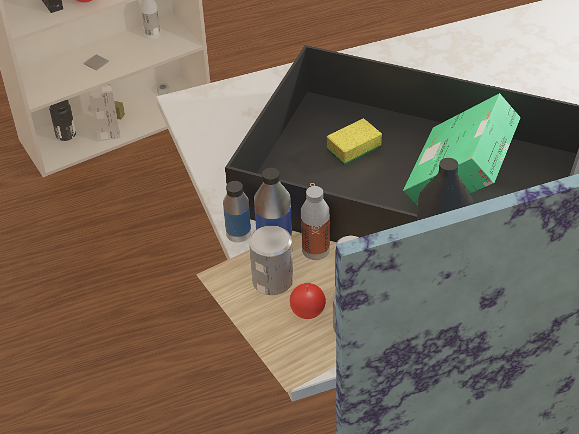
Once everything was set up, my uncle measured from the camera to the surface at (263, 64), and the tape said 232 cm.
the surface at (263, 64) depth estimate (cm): 232
